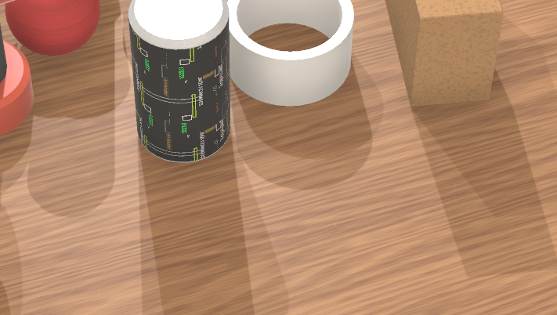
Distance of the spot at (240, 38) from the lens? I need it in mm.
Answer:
It's 1171 mm away.
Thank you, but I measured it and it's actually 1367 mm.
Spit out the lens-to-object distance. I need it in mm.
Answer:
Depth: 1367 mm.
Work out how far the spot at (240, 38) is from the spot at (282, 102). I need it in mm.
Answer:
It comes to 67 mm.
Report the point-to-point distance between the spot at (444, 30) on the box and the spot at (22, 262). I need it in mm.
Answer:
Straight line: 381 mm.
